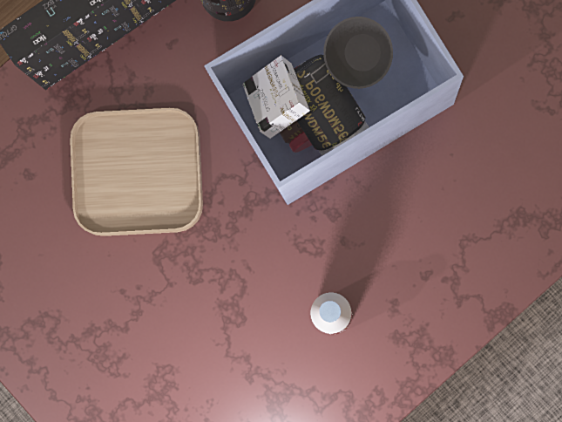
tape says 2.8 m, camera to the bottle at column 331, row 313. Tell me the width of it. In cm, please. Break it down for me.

Depth = 280.0 cm (as stated)
Opposite edges: (311, 313), (351, 313)
Size in the image = 351 - 311 = 40 px
Focal length ≈ 1380 px
Physical size = depth * size in the image / focal length = 280.0 * 40 / 1380 = 8.1 cm
